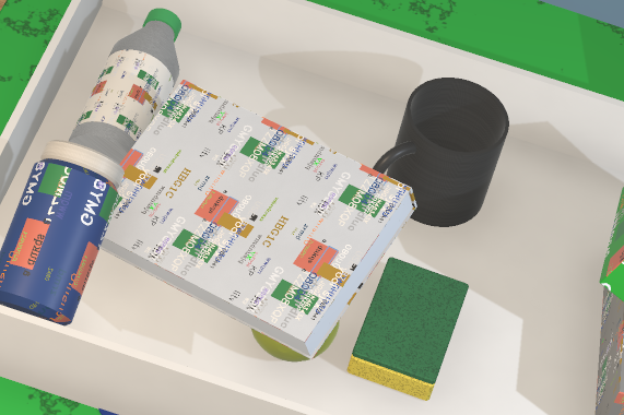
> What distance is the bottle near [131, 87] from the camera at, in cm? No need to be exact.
roughly 177 cm
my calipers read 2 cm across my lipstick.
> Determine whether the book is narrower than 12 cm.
no
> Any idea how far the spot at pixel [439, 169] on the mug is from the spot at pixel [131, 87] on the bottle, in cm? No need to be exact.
roughly 25 cm
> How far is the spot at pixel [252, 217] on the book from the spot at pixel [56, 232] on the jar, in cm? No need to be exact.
roughly 15 cm
